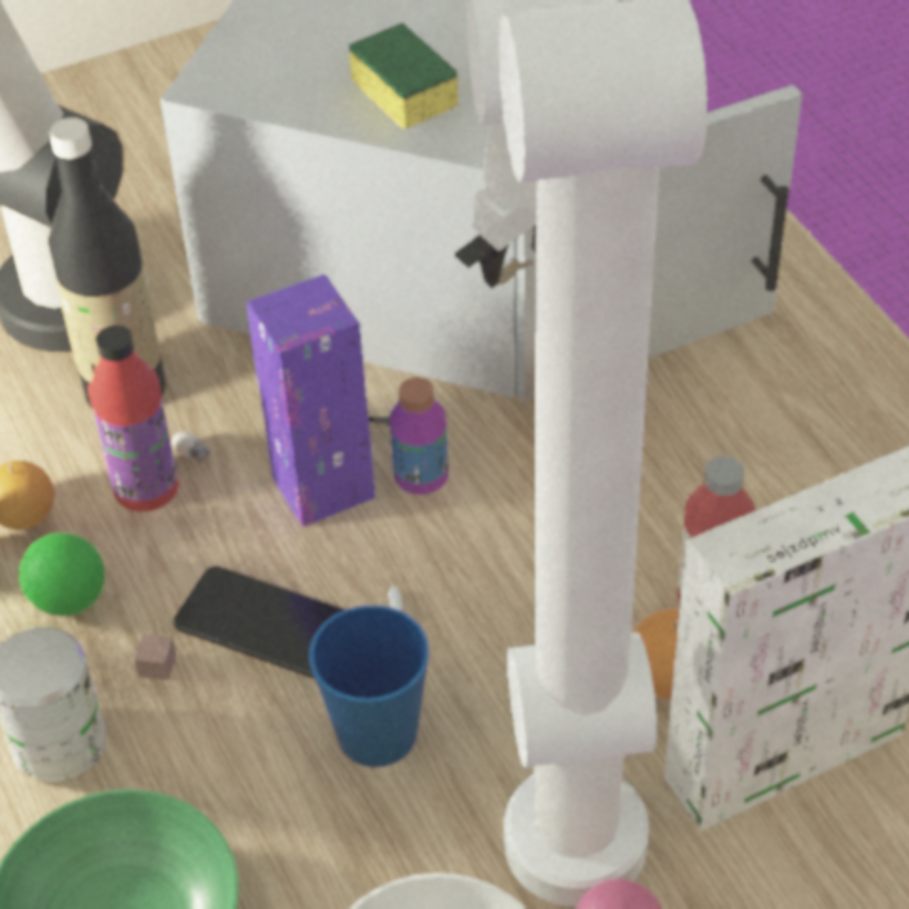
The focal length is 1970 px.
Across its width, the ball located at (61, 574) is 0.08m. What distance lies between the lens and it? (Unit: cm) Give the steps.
Real span = 8.0 cm, as given
Edge pixels: (24, 593), (99, 556)
Span in pixels = √((99 − 24)² + (593 − 556)²) = 84 px
Depth = focal length × real span / span in pixels = 1970 × 8.0 / 84 = 187.6 cm
